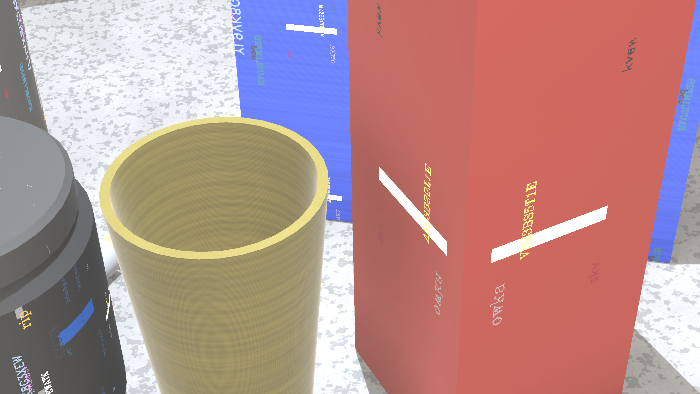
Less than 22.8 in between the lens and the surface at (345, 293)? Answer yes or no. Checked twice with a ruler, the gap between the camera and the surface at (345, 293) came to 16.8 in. Yes.
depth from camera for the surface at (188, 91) 20.9 in.
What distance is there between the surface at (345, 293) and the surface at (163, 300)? 5.2 in.
